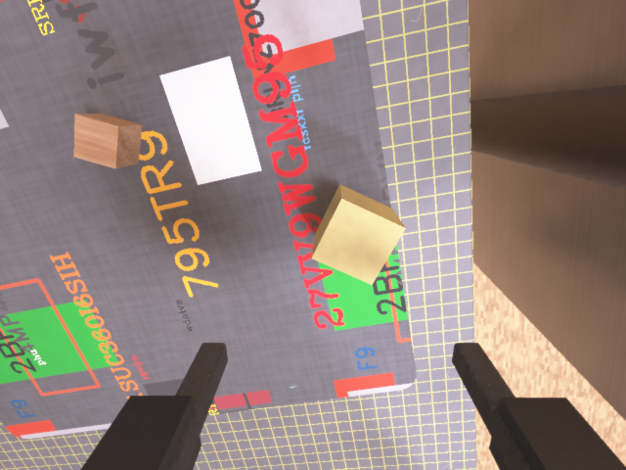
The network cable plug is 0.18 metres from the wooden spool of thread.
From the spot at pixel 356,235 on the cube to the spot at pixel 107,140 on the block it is 0.16 metres.
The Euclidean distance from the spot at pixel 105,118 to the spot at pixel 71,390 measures 0.26 metres.
